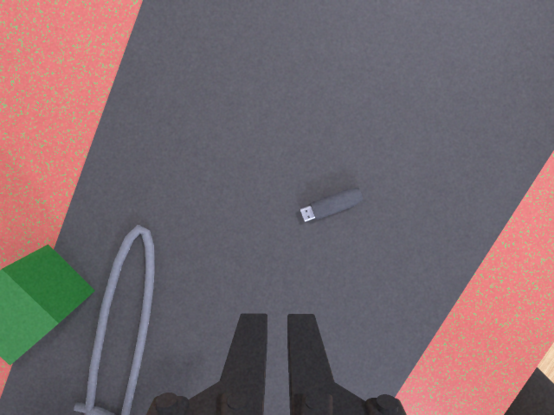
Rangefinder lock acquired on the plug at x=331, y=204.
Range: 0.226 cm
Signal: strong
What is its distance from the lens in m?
About 0.226 meters, going by the photo. Is 0.226 cm a typo?
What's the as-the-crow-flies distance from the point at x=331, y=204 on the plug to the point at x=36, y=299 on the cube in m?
0.169 meters
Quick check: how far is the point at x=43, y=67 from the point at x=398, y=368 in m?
0.283 meters
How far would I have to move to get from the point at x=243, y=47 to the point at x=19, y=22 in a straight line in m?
0.125 meters
